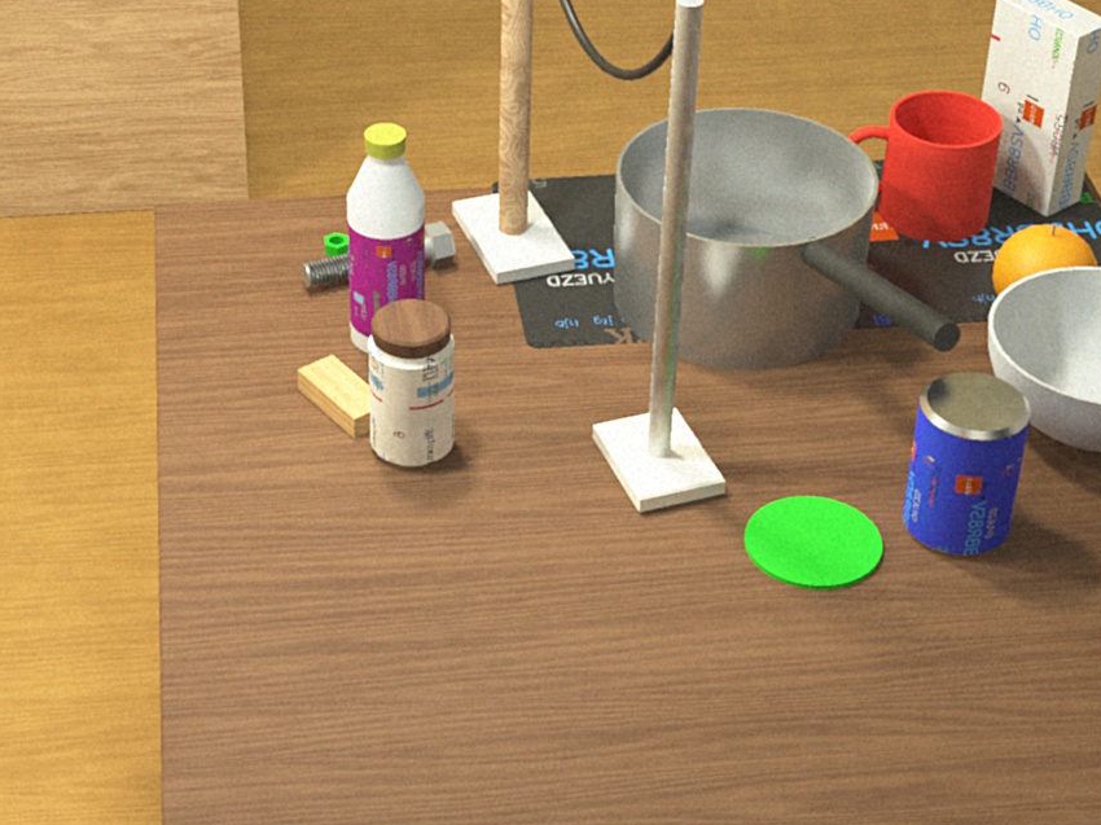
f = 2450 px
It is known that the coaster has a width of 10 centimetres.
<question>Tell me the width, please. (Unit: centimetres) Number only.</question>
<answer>10</answer>
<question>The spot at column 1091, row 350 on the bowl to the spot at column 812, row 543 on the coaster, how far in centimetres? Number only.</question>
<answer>33</answer>
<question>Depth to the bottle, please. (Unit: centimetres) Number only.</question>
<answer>192</answer>
